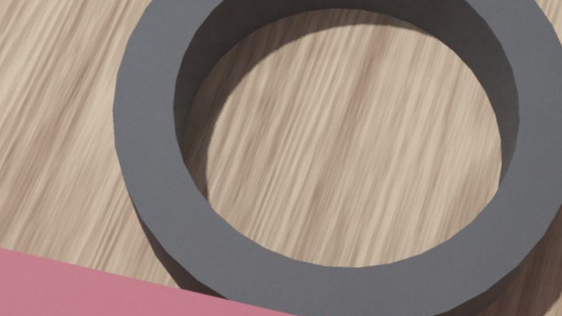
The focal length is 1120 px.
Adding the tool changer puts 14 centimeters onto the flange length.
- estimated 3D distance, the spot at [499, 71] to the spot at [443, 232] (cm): 4
